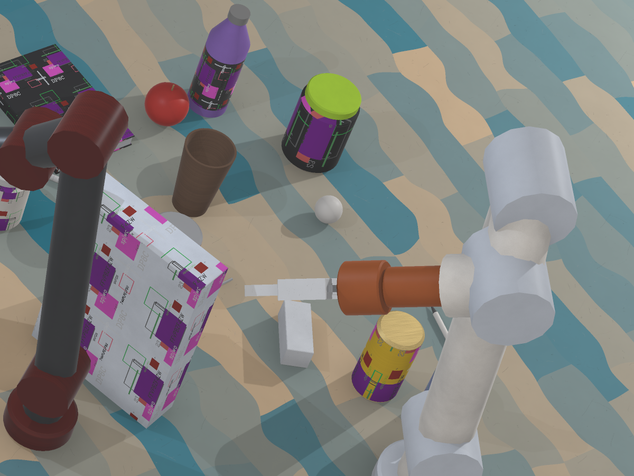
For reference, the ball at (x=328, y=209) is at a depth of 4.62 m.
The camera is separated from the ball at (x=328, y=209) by 4.62 m.
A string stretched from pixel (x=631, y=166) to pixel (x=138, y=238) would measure 1.36 m.
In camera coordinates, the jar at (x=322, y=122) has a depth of 4.63 m.
